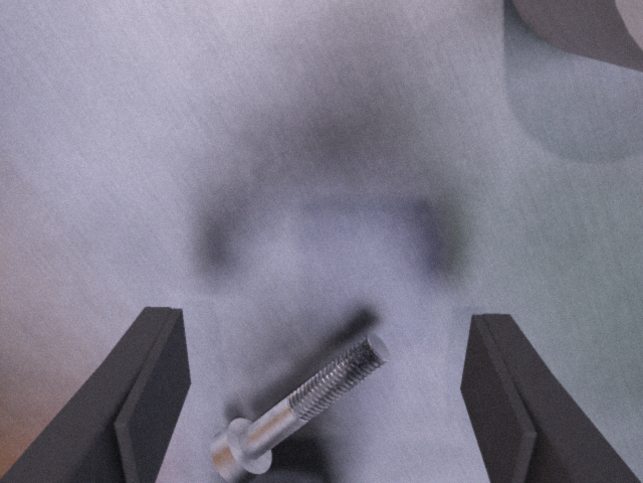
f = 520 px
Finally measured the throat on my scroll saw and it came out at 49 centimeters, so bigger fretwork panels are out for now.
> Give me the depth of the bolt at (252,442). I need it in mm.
162 millimeters
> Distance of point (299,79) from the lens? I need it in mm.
128 millimeters
